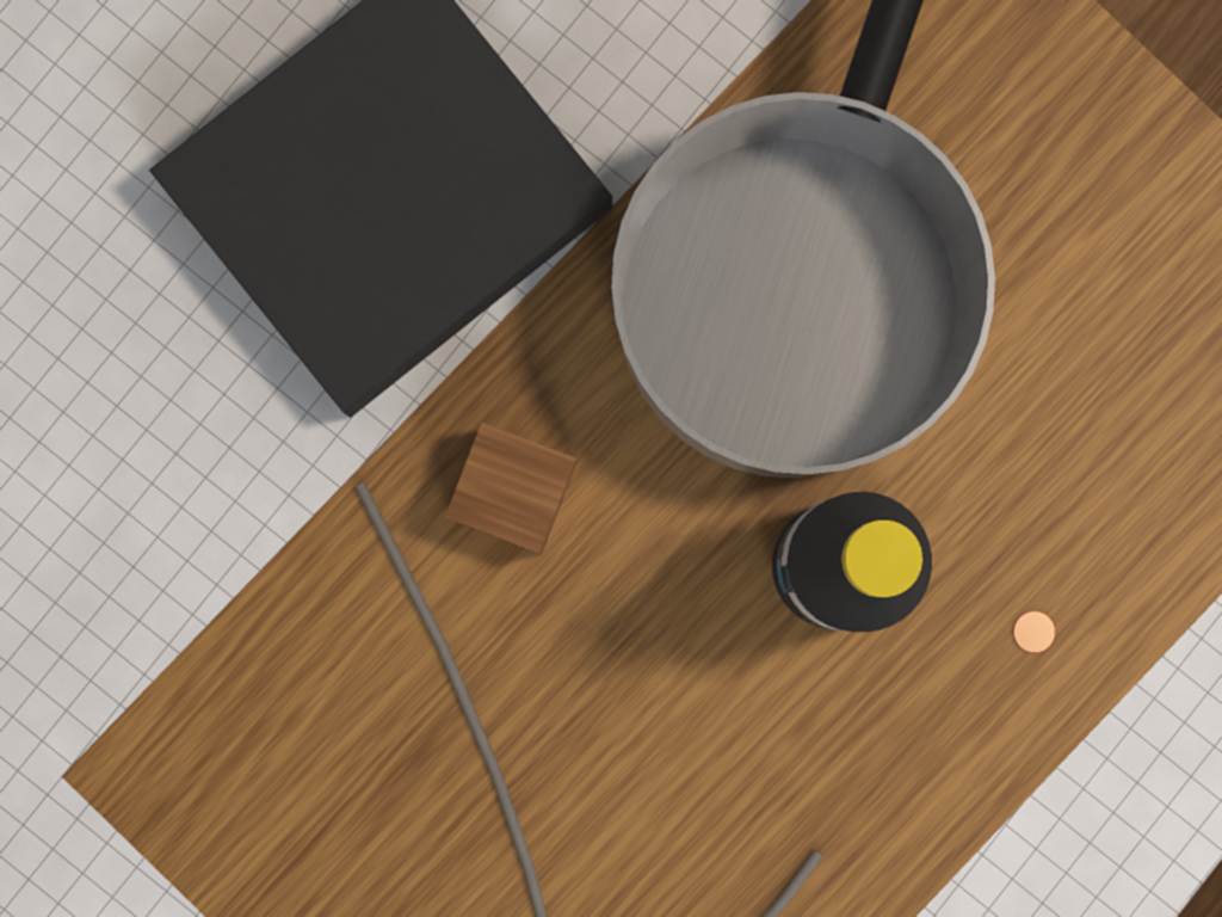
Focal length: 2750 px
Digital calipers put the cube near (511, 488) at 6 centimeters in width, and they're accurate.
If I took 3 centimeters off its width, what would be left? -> 3 centimeters
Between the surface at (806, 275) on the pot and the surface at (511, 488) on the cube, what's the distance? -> 22 centimeters
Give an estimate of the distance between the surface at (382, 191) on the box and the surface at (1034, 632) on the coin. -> 47 centimeters
